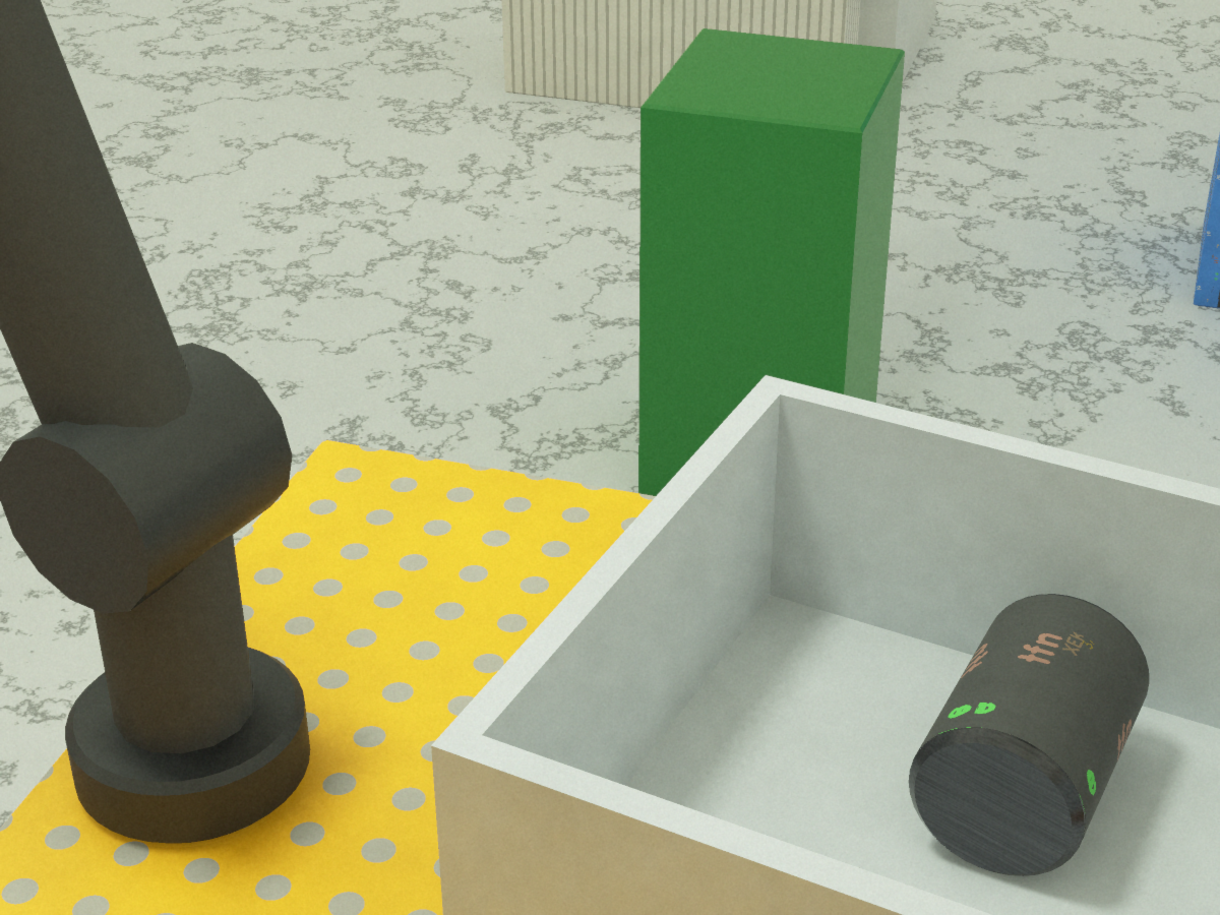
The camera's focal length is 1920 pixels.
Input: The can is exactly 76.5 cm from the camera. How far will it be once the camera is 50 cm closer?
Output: 26.5 cm
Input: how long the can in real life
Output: 12.6 cm
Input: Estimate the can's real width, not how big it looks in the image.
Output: 7.1 cm
